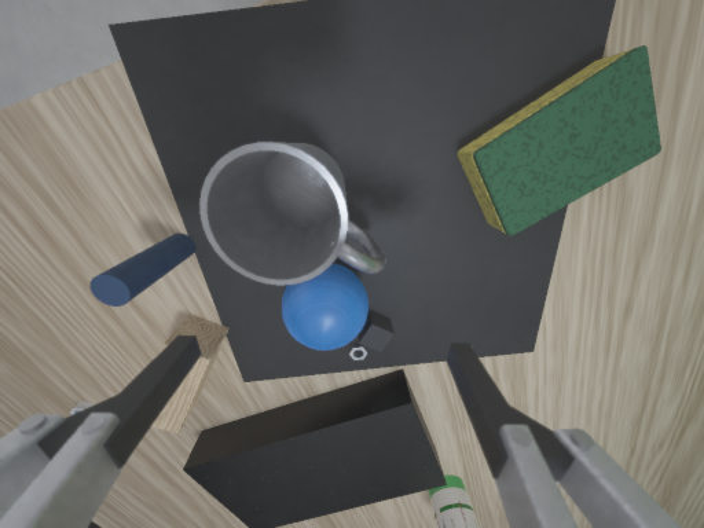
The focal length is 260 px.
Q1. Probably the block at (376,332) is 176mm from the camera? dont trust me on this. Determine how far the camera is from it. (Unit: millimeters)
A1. 236mm.

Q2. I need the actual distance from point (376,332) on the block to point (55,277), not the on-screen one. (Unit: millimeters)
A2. 282mm.

